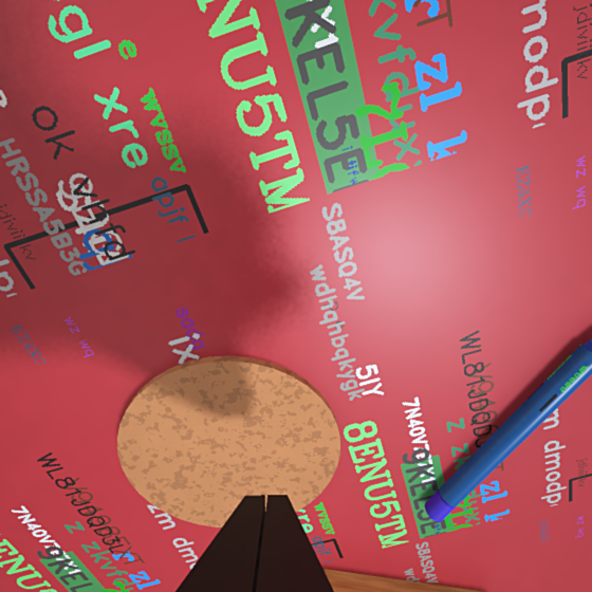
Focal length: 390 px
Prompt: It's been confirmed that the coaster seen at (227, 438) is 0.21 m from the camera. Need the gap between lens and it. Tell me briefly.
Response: It's 0.21 m away.

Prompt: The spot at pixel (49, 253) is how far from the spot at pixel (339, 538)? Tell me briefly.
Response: 0.24 m

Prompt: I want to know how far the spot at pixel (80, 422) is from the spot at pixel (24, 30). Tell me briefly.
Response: I get 0.18 m.

